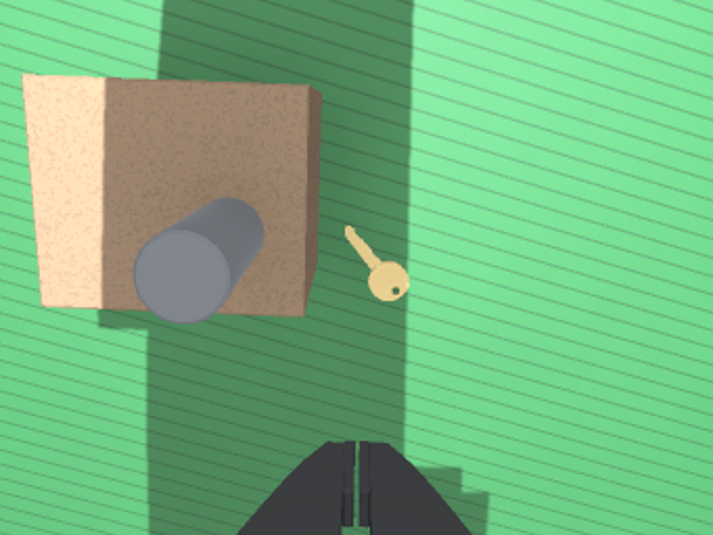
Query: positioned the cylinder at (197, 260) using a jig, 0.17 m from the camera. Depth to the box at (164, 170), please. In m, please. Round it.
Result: Approx. 0.23 m
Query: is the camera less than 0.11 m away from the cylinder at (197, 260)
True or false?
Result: False
